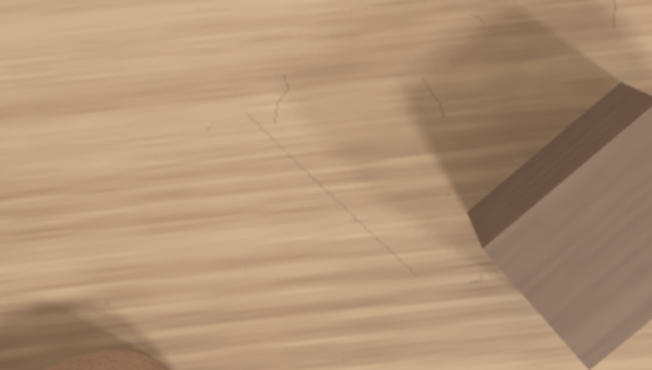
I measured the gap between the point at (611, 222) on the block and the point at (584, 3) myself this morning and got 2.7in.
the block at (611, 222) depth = 10.6in
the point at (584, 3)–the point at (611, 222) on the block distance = 2.7in
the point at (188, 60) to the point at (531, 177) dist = 4.1in
